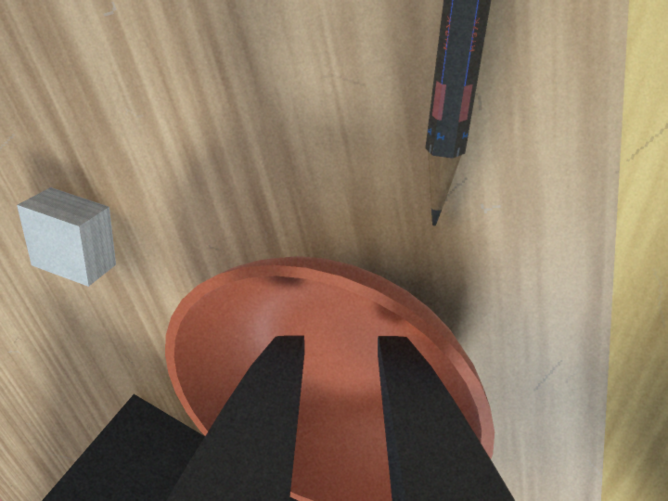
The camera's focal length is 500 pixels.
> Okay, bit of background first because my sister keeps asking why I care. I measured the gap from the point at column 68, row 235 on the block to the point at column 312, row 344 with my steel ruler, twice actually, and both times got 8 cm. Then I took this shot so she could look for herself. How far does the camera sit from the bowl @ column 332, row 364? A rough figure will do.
15 cm from the camera.
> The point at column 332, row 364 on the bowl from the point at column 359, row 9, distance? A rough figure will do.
Straight line: 10 cm.
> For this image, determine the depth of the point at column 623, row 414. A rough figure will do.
13 cm from the camera.
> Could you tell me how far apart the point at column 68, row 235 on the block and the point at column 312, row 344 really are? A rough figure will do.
8 cm
